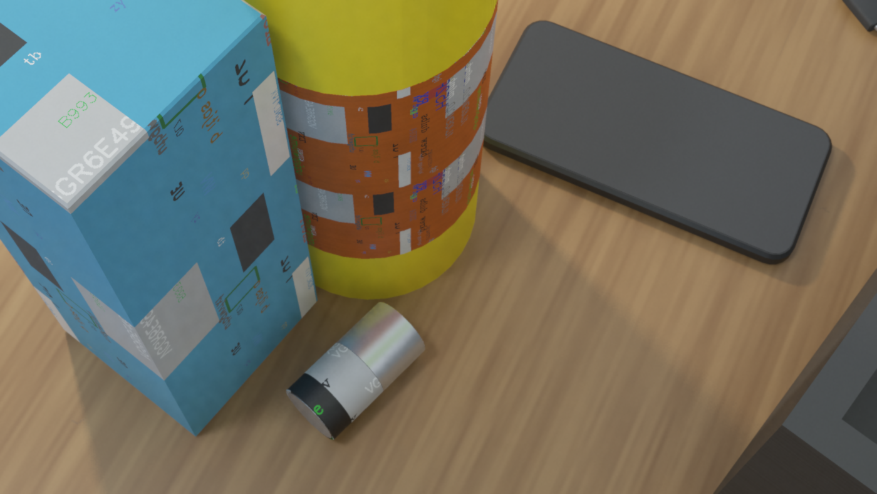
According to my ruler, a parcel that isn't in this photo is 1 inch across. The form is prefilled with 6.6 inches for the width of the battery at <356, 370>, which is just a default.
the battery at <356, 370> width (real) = 1 inch
